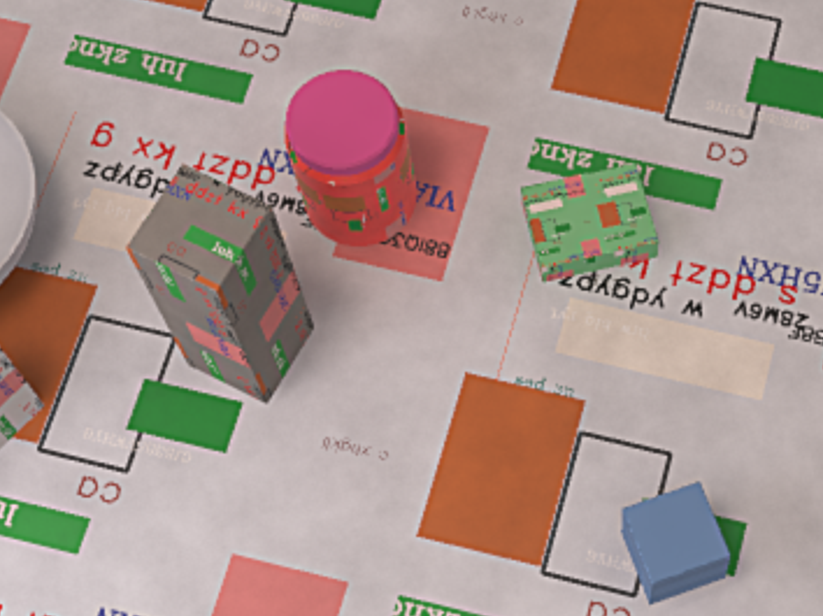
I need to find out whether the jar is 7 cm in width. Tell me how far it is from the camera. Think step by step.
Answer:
Physical size: about 8.2 cm
Endpoints: (293, 169), (407, 146)
Size in the image = sqrt((407 - 293)^2 + (169 - 146)^2) = 116 px
Focal length: about 1830 px
Distance from the camera = focal length * physical size / size in the image = 1830 * 8.2 / 116 = 129.4 cm
